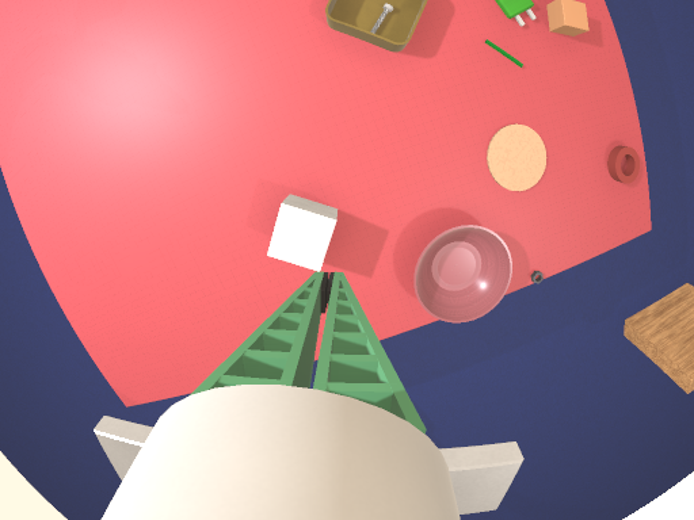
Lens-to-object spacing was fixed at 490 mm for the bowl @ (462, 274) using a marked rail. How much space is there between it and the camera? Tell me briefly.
490 mm from the camera.
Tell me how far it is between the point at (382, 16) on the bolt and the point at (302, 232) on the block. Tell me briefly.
Straight line: 286 mm.
